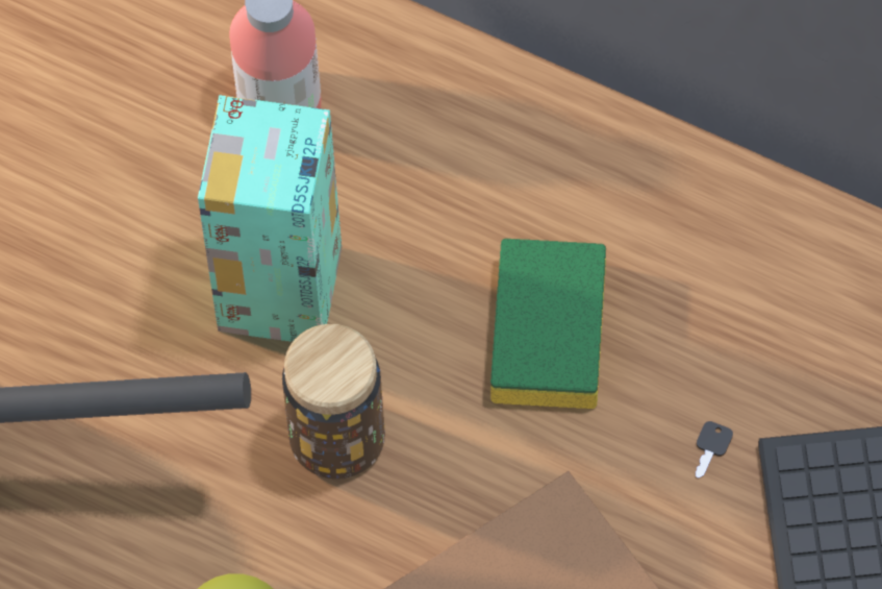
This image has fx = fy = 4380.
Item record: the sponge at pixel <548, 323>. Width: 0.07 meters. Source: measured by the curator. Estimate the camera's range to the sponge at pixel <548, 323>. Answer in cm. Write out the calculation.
Actual size = 7.0 cm (given)
Opposite edges: (495, 320), (601, 326)
Size in pixels = √((601 − 495)² + (326 − 320)²) = 106 px
Distance = focal length × actual size ÷ size in pixels = 4380 × 7.0 ÷ 106 = 289.2 cm
